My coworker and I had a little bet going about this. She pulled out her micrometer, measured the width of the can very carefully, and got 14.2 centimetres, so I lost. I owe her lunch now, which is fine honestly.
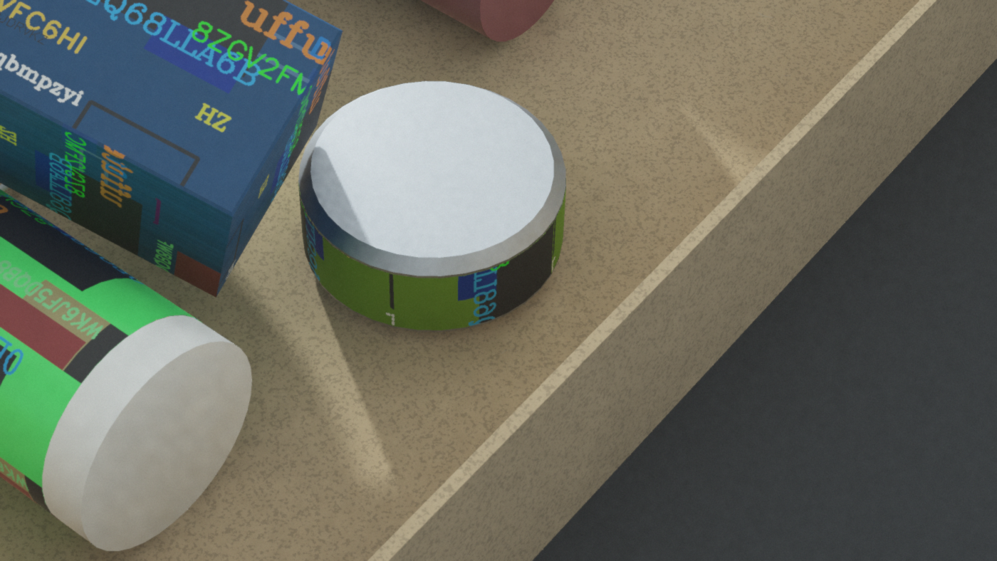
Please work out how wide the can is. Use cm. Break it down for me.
Actual size ≈ 14.2 cm (from the question)
Answer: 14.2 cm
